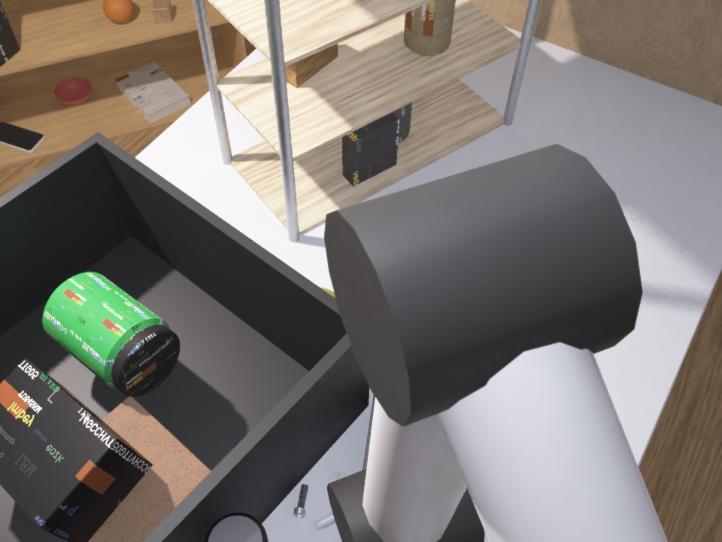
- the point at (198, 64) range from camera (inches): 87
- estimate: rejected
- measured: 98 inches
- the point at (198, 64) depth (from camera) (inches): 98
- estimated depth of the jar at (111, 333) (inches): 33.2
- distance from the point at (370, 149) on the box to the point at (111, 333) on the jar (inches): 18.8
